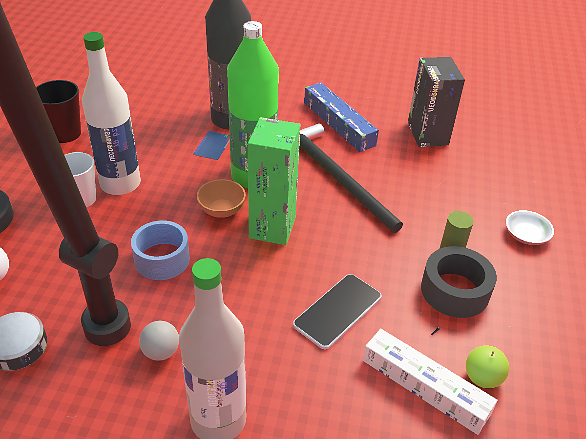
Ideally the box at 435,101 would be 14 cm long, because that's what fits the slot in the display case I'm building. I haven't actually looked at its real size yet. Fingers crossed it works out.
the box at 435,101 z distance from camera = 129 cm
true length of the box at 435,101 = 18 cm
